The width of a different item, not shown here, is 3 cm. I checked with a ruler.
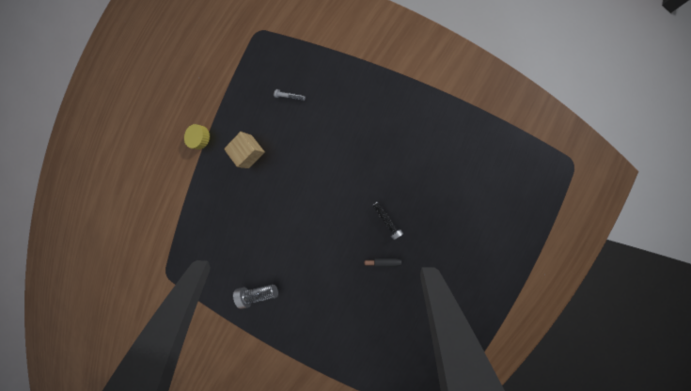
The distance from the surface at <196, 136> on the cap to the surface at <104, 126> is 22 cm.
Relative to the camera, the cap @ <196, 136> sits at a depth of 36 cm.
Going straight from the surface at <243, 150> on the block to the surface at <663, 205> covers 173 cm.
